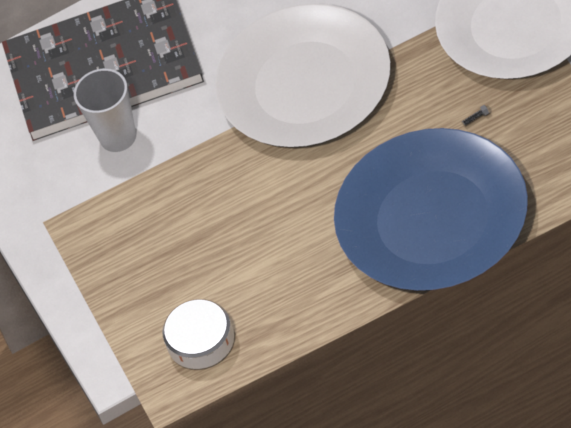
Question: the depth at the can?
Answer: 404 centimeters.

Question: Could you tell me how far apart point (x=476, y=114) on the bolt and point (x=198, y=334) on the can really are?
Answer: 47 centimeters.

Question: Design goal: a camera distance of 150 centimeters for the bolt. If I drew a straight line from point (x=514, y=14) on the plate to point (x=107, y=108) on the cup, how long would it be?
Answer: 54 centimeters.

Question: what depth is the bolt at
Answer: 419 centimeters.

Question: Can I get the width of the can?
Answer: 8 centimeters.

